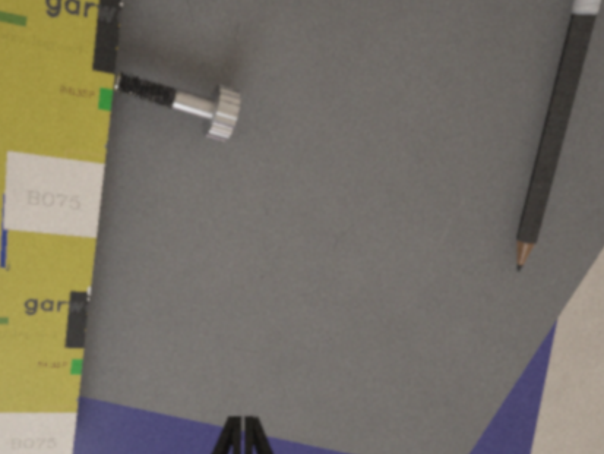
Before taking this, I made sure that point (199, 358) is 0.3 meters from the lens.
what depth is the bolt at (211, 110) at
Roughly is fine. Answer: Approx. 0.24 meters
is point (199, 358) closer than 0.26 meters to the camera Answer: No
